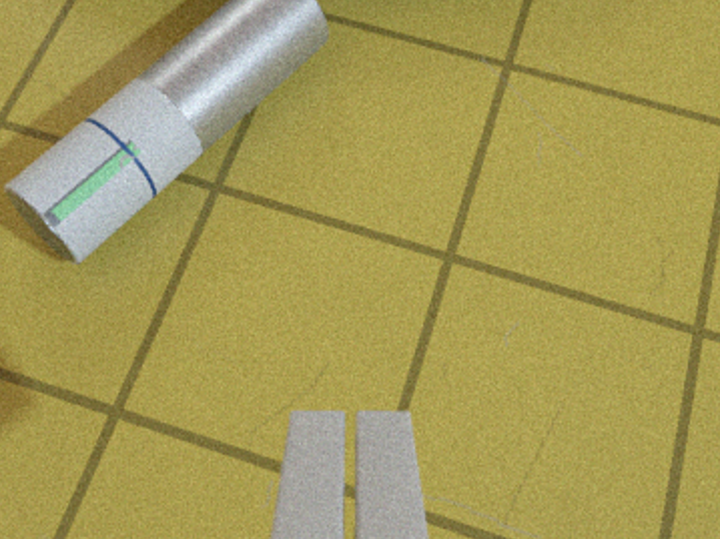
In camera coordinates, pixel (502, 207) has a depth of 7.3 inches.
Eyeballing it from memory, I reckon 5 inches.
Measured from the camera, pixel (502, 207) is 7.3 inches away.
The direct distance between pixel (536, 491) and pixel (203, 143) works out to 3.3 inches.
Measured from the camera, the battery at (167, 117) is 6.7 inches away.
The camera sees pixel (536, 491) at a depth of 6.4 inches.
